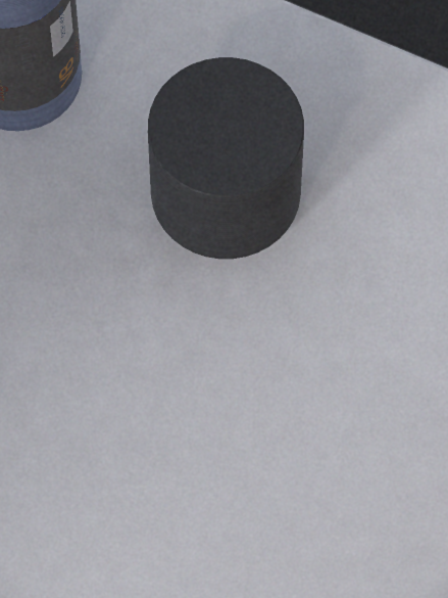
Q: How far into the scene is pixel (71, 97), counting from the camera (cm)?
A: 101cm
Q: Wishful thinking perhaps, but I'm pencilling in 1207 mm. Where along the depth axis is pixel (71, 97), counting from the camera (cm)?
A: 101cm
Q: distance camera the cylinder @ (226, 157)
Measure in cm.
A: 95.1cm
